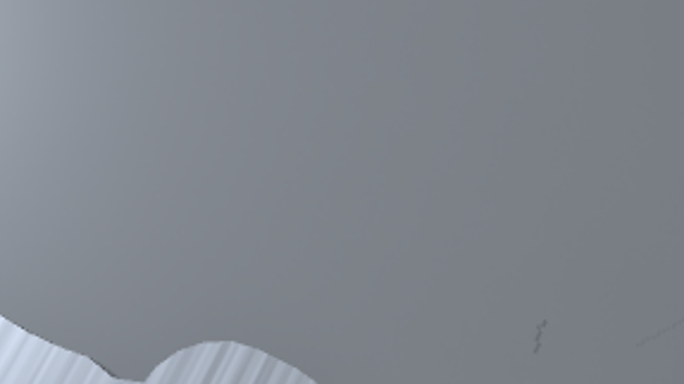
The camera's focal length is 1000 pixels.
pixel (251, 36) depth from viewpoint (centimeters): 12
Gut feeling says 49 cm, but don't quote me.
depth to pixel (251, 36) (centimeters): 12
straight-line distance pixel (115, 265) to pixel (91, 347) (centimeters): 1
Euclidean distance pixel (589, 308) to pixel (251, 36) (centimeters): 5
